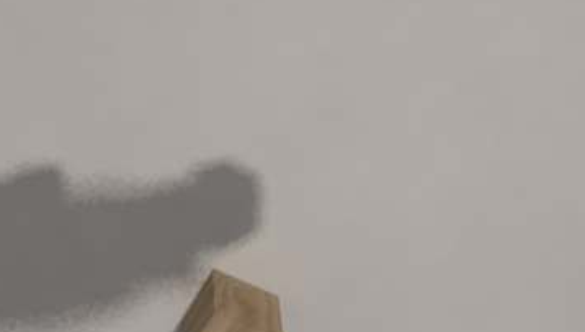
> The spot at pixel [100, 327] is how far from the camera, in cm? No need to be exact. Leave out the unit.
22
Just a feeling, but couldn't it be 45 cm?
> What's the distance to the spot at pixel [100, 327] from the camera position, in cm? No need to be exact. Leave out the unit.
22
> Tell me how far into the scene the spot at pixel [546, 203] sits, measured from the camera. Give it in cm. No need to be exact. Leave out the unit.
22
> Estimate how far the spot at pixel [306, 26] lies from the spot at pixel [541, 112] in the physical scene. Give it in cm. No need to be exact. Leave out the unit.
6
